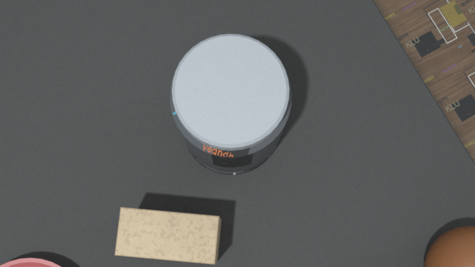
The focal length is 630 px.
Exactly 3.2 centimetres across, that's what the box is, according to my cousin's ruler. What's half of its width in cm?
1.6 cm
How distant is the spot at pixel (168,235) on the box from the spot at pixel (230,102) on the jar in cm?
10.7 cm
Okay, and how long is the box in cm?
6.9 cm
